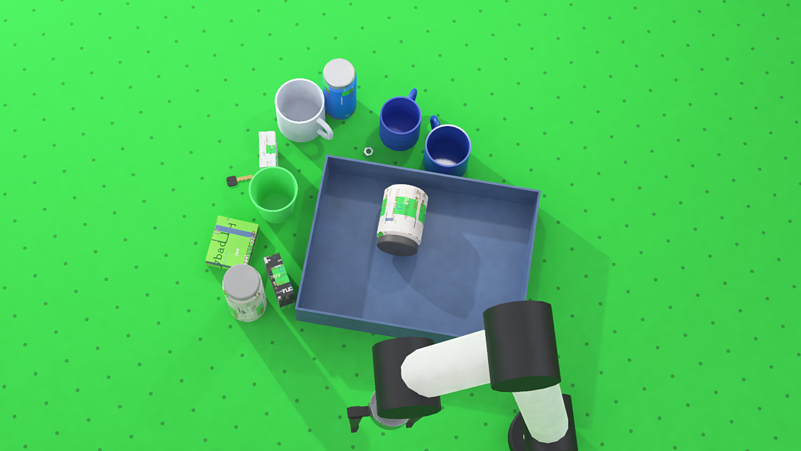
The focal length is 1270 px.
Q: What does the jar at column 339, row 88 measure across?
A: about 0.06 meters
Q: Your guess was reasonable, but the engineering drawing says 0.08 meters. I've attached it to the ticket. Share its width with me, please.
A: 0.08 meters
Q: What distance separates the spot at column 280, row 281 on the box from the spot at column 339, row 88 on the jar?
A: about 0.48 meters
